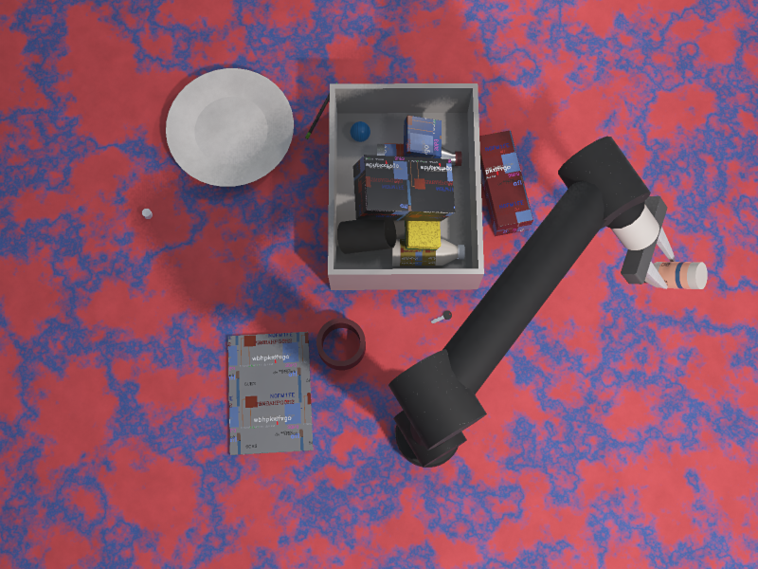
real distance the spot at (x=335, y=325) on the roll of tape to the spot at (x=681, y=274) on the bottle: 0.67 meters.
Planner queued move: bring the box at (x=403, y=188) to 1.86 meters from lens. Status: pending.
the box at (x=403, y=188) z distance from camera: 1.82 meters.
